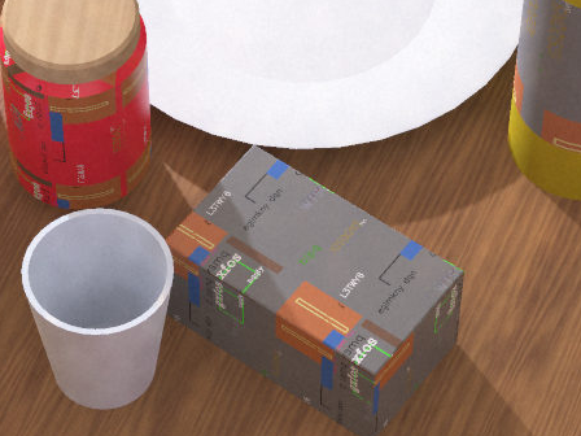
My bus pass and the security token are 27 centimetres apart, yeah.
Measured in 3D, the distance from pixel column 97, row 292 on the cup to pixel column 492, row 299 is 20 centimetres.
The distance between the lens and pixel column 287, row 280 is 143 centimetres.
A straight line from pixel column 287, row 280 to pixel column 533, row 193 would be 17 centimetres long.
